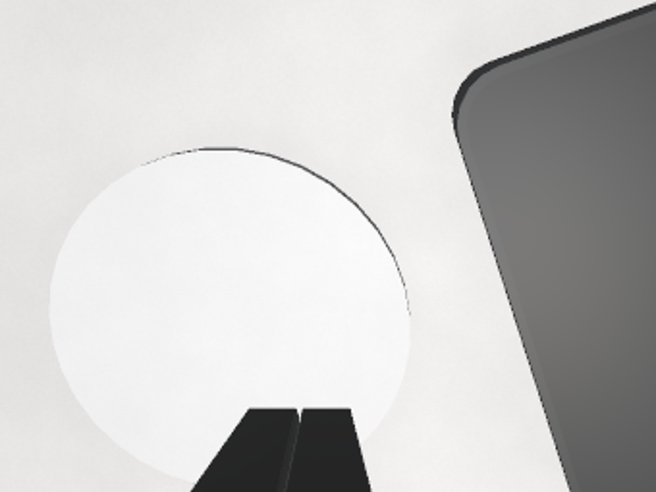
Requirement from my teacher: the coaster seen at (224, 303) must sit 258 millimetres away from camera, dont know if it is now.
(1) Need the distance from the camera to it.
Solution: 215 millimetres
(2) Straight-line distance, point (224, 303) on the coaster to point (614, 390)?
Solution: 110 millimetres
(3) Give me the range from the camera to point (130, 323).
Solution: 219 millimetres
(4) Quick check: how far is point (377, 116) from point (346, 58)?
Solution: 16 millimetres
